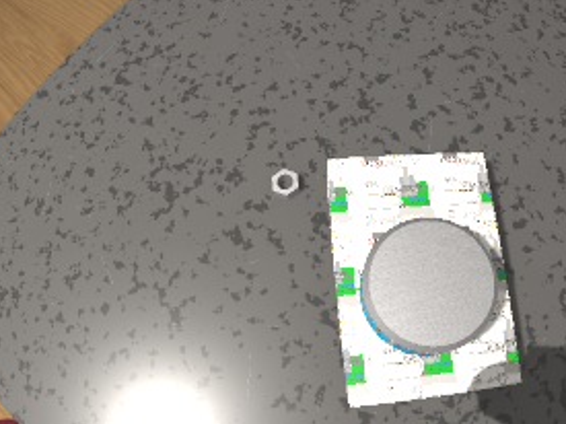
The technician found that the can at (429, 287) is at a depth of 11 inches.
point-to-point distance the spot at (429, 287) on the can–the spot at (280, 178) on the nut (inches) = 6
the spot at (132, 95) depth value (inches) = 17
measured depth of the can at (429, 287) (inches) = 11
